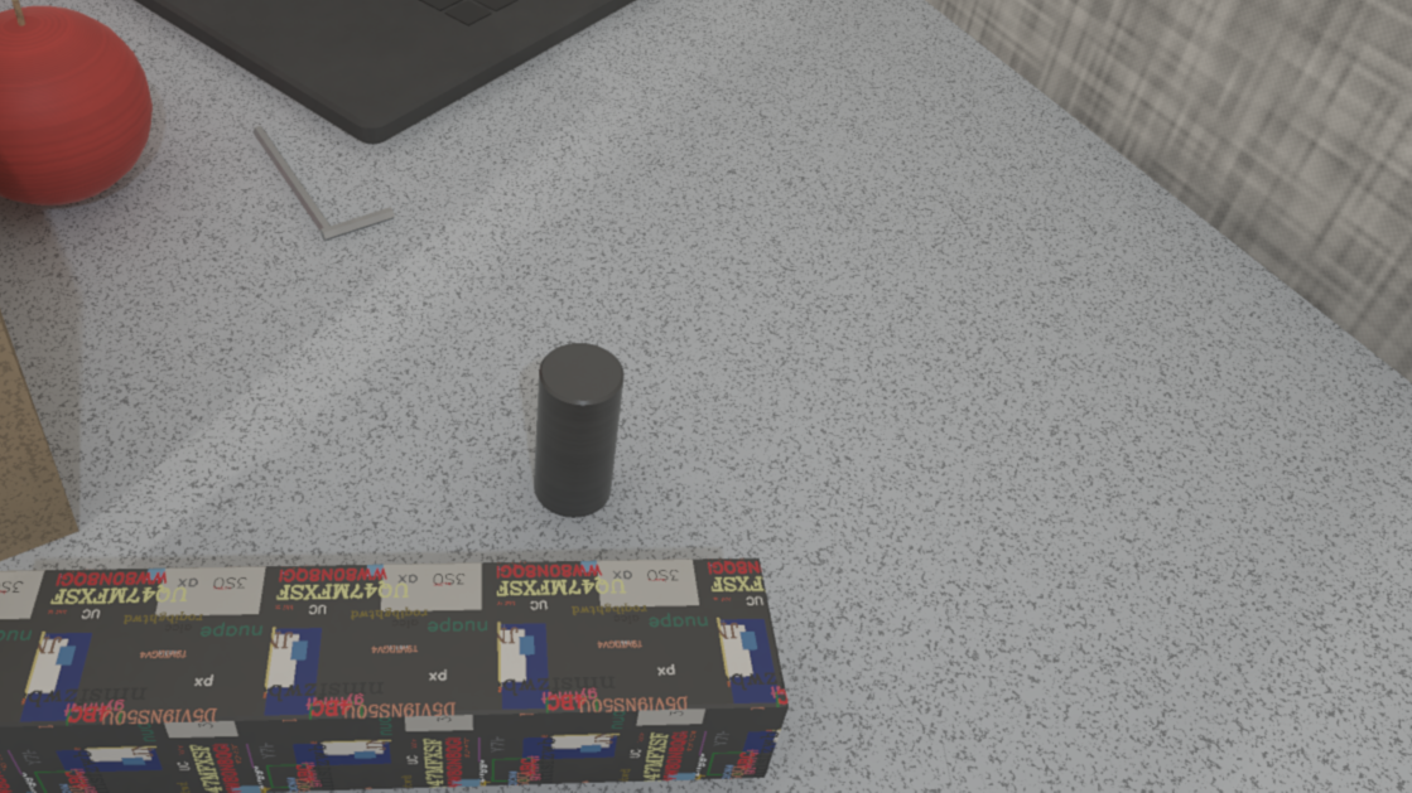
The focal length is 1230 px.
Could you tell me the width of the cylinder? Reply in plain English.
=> Maybe 2.4 centimetres.
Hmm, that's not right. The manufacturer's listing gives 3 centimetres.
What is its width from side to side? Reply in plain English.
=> 3 centimetres wide.
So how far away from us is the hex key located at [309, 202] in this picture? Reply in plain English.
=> 61.5 centimetres from the camera.
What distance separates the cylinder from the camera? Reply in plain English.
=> It's 45 centimetres away.
